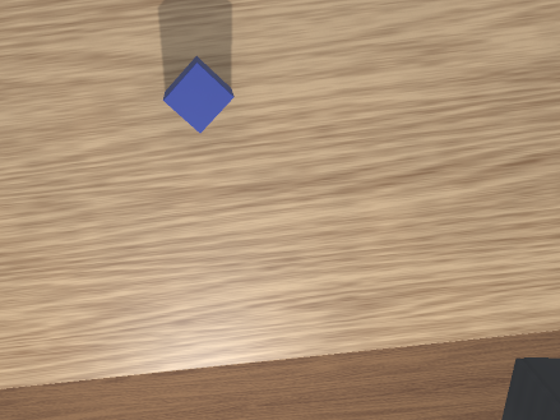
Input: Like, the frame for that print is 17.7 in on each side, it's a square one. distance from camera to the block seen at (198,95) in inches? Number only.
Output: 13.7
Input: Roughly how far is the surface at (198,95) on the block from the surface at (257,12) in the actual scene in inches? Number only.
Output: 2.7
